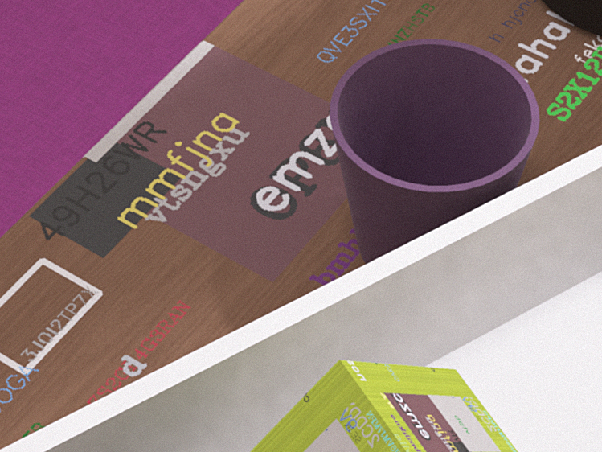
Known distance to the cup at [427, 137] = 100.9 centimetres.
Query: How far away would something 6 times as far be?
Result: 605.4 centimetres
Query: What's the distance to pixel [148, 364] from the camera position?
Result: 96 centimetres
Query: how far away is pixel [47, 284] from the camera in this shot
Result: 99.5 centimetres
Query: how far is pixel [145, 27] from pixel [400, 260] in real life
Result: 181.6 centimetres
